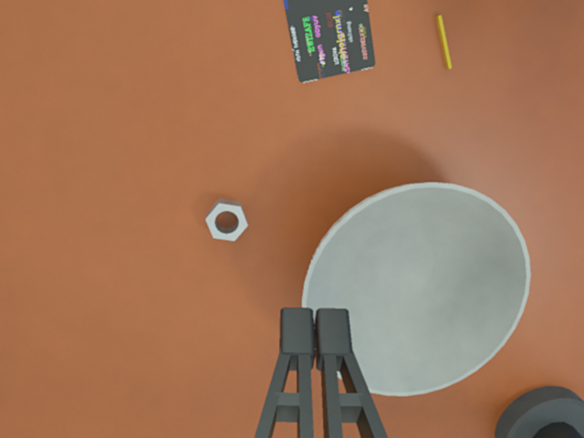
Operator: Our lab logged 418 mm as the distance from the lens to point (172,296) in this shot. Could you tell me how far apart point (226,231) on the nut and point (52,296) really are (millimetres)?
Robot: 156 mm
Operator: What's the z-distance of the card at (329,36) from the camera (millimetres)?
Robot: 366 mm
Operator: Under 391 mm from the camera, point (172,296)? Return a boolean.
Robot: false
